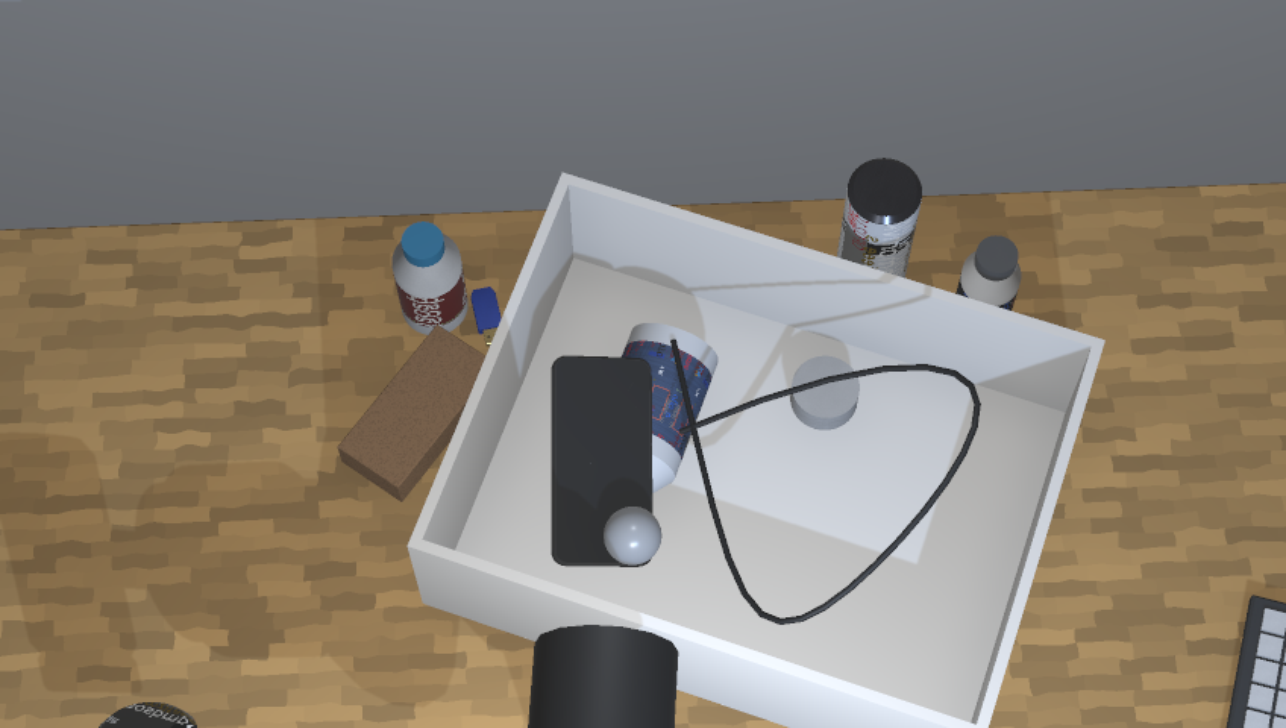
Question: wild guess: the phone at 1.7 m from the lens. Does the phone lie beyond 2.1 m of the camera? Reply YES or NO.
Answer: NO

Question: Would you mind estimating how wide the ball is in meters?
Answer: 0.04

